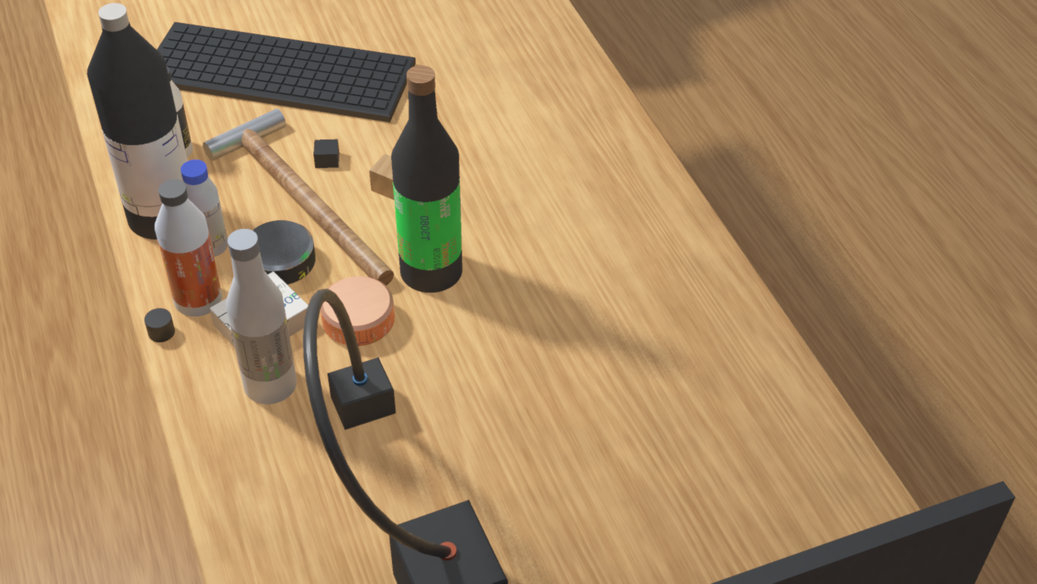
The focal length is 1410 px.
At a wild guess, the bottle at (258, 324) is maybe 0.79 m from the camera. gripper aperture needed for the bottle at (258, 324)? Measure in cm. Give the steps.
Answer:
Distance ≈ 148.3 cm
Endpoints: (229, 321), (284, 311)
Size in the image = √((284 - 229)² + (321 - 311)²) = 56 px
Physical size = distance · size in the image / focal length = 148.3 · 56 / 1410 = 5.9 cm
